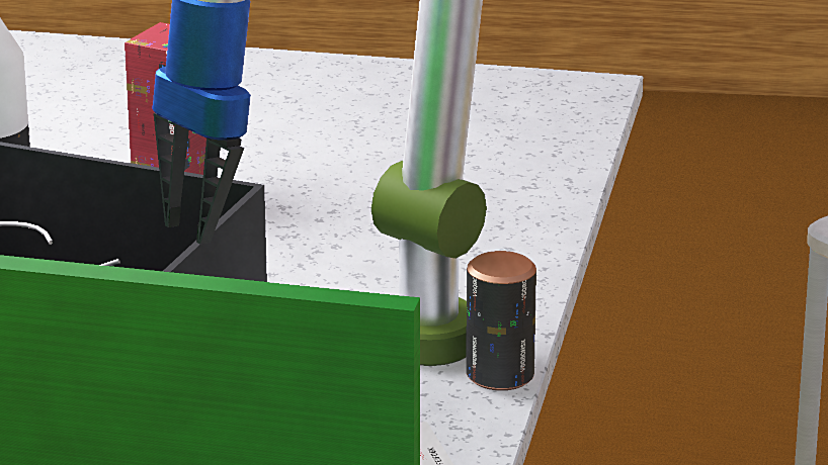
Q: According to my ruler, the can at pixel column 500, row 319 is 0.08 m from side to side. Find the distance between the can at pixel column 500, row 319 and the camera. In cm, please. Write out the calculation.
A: Real size = 8.0 cm (as stated)
Edges: (467, 320), (535, 321)
Apparent size = √((535 − 467)² + (321 − 320)²) = 68 px
Focal length ≈ 2300 px
Depth = focal length × real size / apparent size = 2300 × 8.0 / 68 = 270.6 cm
